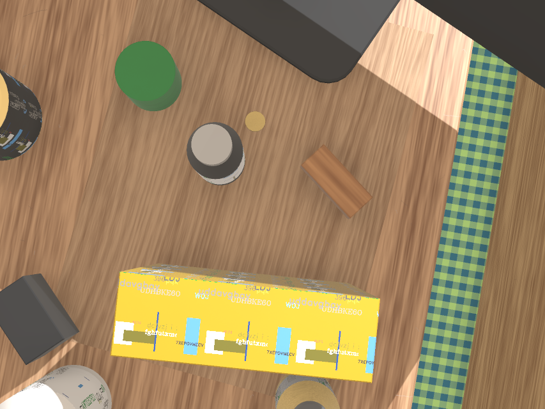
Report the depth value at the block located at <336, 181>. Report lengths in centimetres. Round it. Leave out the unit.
75
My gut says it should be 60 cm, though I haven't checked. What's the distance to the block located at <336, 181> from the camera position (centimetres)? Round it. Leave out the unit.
75
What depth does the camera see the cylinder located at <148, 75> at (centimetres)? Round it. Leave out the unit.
71
